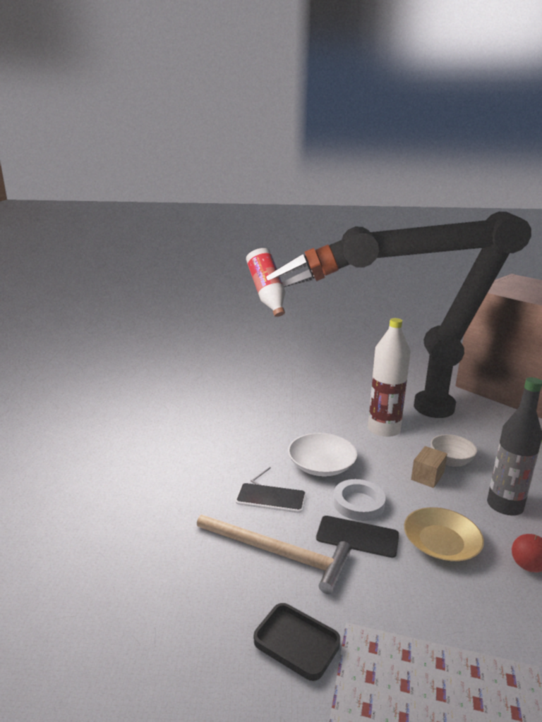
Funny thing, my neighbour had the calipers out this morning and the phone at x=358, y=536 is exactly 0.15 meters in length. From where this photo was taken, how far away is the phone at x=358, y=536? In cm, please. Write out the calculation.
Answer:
Actual span = 15.0 cm, as given
Opposite edges: (318, 528), (397, 544)
Apparent span = √((397 − 318)² + (544 − 528)²) = 81 px
Focal length ≈ 540 px
Depth = focal length × actual span ÷ apparent span = 540 × 15.0 ÷ 81 = 100.0 cm
